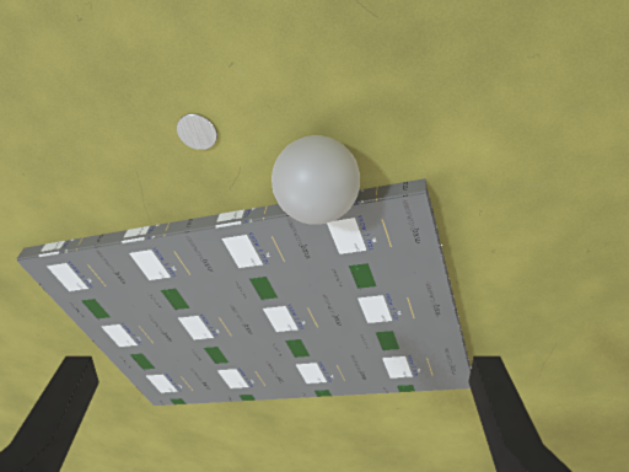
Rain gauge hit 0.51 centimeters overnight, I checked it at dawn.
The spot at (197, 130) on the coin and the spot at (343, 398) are 24 centimeters apart.
